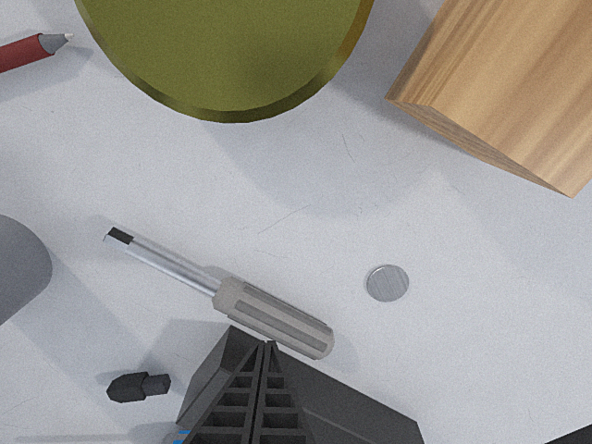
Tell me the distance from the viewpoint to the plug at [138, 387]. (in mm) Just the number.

175

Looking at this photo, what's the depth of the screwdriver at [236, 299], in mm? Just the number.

148

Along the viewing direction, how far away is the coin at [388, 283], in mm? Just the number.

161

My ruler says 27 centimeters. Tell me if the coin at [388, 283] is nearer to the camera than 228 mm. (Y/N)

N.

